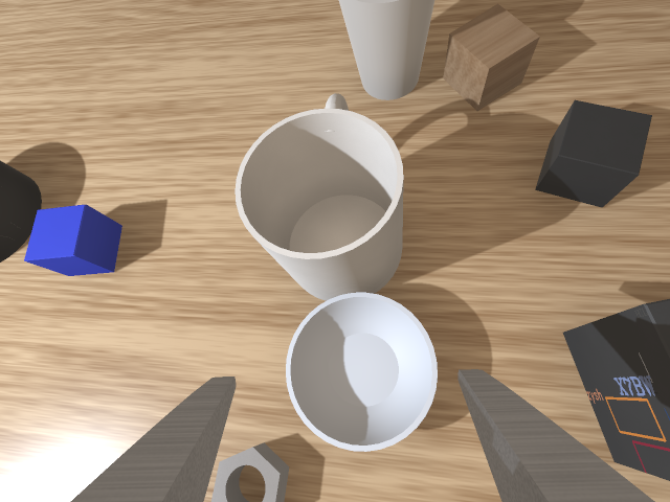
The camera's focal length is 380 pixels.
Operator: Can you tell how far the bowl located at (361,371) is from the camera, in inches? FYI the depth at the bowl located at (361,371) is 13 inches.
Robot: The range from the camera to the bowl located at (361,371) is 13 inches.
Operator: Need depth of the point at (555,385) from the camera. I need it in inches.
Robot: The point at (555,385) is at a depth of 12.1 inches.
